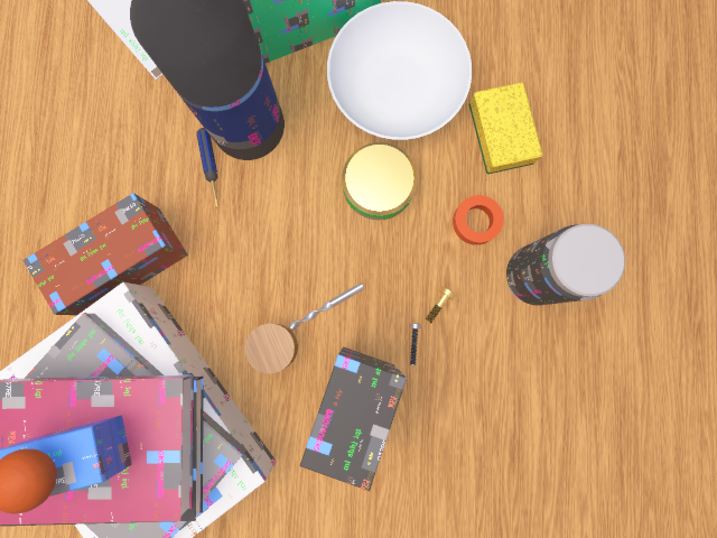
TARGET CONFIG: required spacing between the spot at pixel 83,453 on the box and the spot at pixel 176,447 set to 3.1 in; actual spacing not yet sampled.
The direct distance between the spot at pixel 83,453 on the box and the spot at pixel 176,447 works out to 2.9 in.
